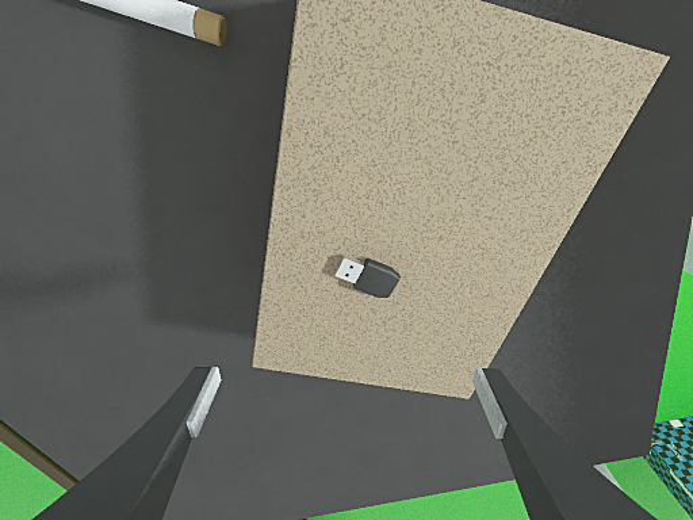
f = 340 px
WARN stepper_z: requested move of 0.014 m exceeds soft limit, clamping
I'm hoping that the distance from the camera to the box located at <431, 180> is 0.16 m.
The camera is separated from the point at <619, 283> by 0.292 m.
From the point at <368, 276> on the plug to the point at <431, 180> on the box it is 0.058 m.
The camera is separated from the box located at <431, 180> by 0.162 m.
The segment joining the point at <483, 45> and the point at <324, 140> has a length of 0.074 m.
